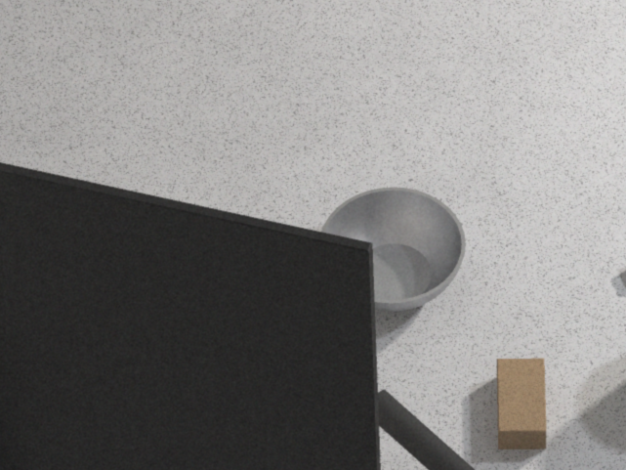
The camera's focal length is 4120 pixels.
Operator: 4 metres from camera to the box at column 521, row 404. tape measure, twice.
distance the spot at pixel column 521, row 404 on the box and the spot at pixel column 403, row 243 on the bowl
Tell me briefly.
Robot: 0.25 metres
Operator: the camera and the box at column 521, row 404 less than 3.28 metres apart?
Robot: Nope.
